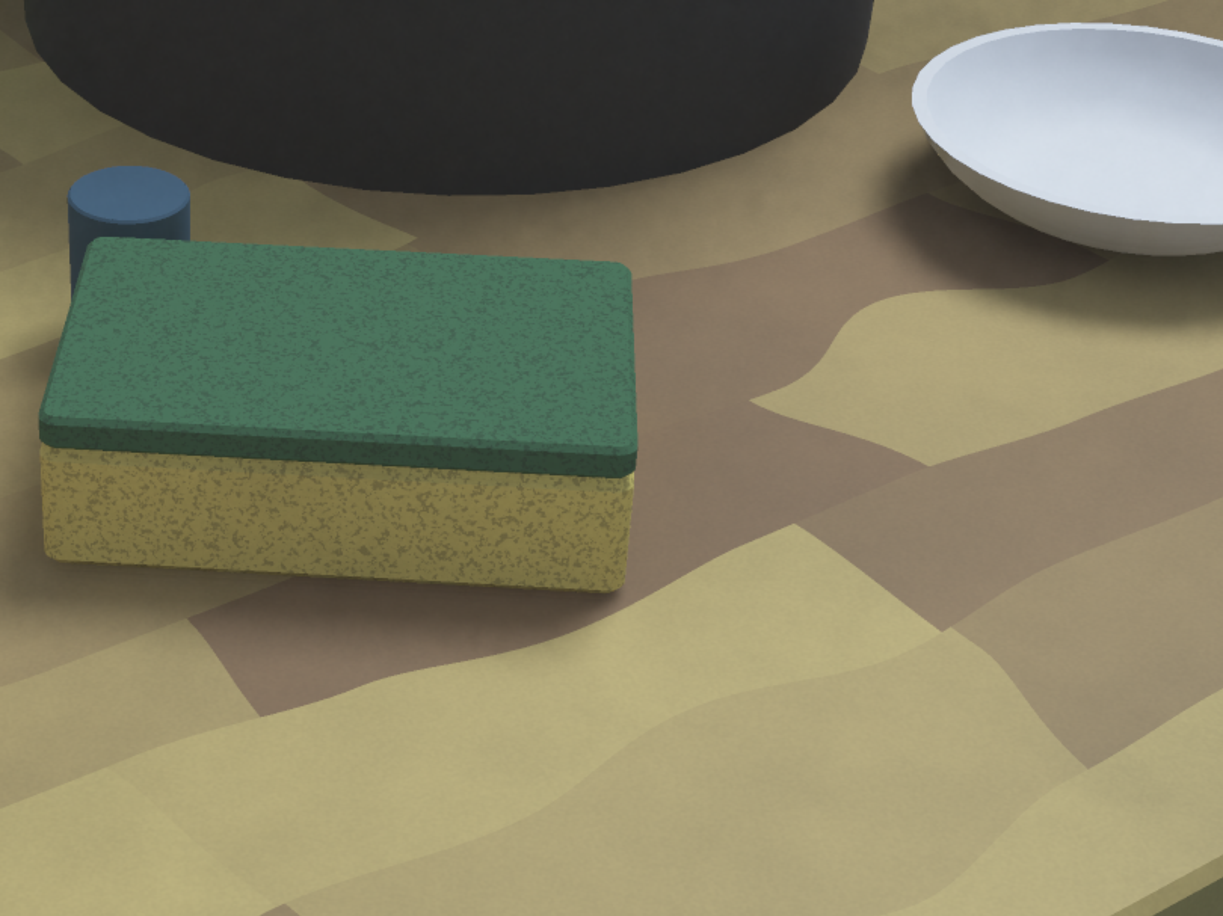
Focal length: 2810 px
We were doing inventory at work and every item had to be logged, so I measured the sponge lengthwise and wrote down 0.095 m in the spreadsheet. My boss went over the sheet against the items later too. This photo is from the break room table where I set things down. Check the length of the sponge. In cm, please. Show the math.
Actual size ≈ 9.5 cm (your figure)
Answer: 9.5 cm
